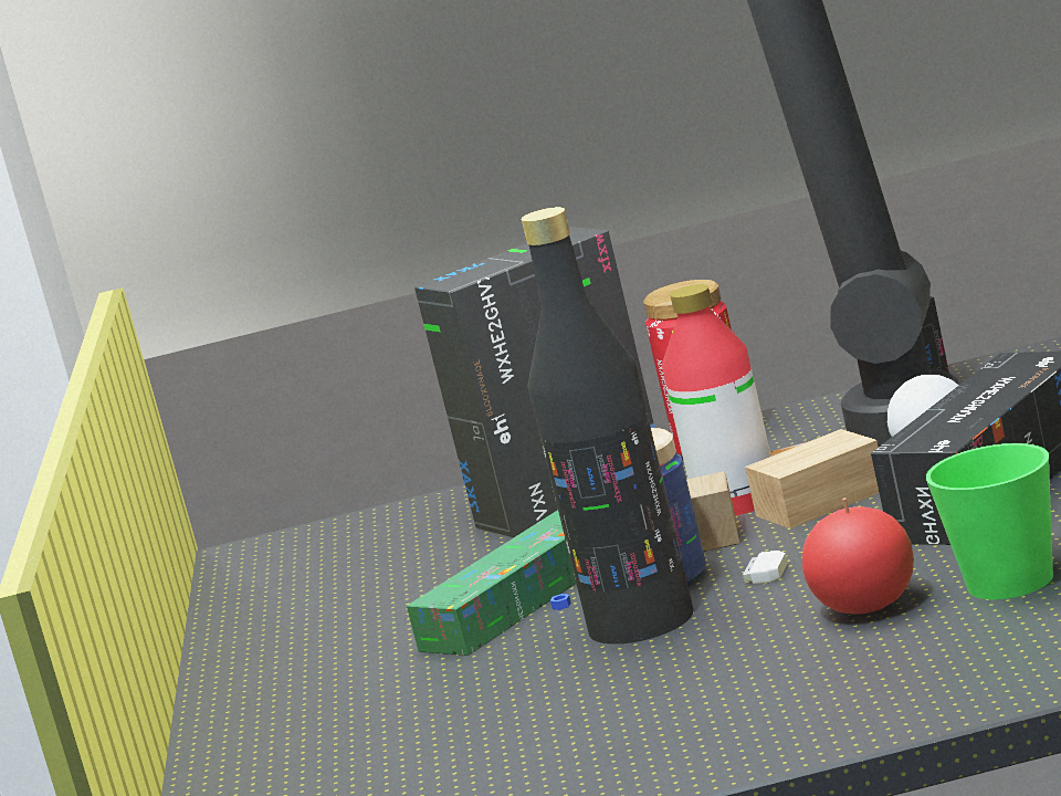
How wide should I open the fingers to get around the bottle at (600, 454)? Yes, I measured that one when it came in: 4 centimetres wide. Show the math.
Actual size ≈ 4.0 cm, as given
Answer: 4.0 cm
